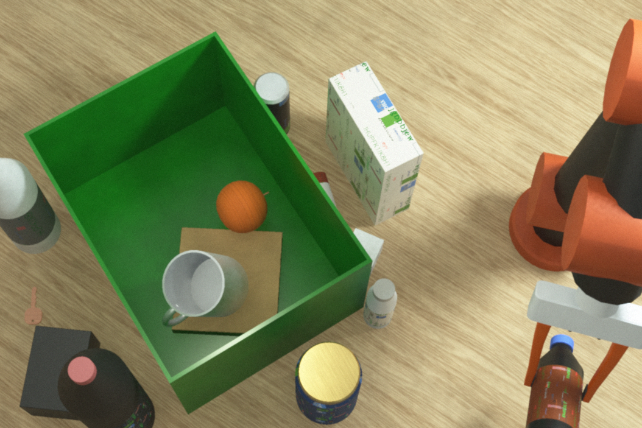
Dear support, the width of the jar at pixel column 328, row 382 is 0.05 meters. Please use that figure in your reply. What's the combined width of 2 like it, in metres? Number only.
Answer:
0.1
